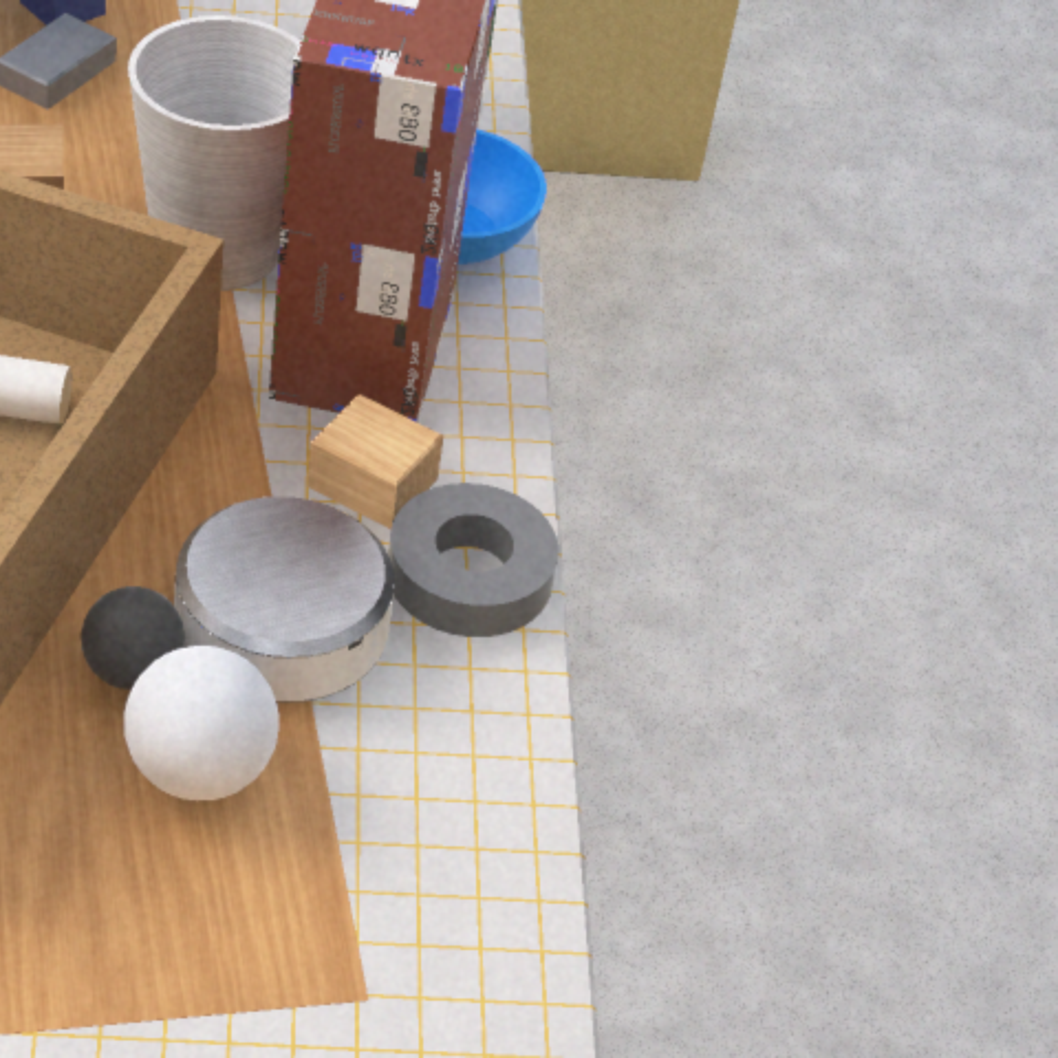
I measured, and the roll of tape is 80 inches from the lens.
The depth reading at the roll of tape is 80 inches.
